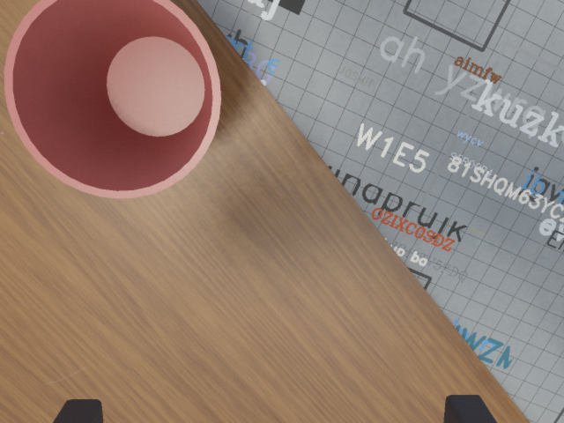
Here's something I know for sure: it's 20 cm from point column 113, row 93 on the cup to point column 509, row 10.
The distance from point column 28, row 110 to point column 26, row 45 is 2 cm.
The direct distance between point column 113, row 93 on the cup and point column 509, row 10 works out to 20 cm.
